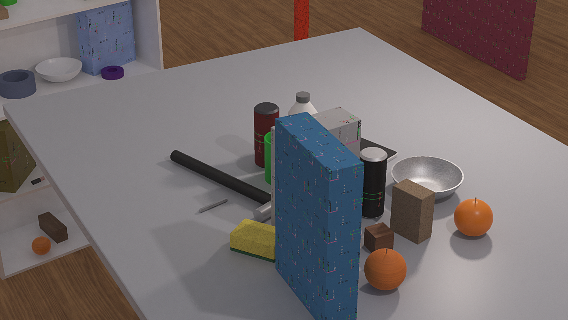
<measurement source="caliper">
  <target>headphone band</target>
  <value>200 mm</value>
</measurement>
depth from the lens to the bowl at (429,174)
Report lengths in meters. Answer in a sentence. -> The range from the camera to the bowl at (429,174) is 1.88m.
